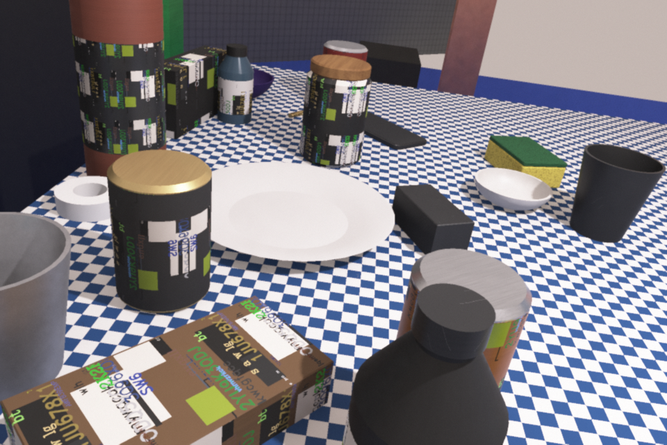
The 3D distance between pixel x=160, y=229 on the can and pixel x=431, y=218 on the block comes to 0.266 m.
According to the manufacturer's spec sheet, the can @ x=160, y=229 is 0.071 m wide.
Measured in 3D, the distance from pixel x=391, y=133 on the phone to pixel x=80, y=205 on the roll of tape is 0.485 m.
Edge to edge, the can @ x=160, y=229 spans 0.071 m.
